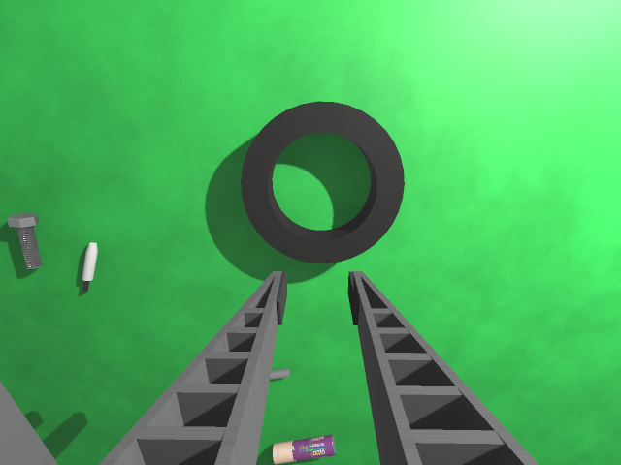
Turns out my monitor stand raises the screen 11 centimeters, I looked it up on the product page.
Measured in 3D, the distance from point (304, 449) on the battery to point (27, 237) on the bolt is 32 centimeters.
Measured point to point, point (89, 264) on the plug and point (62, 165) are 8.1 centimeters apart.
